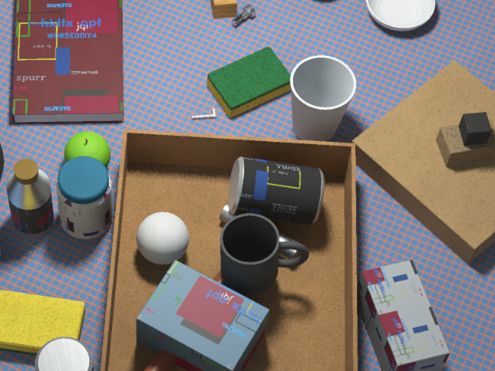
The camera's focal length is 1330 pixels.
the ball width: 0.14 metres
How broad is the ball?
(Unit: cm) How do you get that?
True size = 14.0 cm (given)
Answer: 14.0 cm
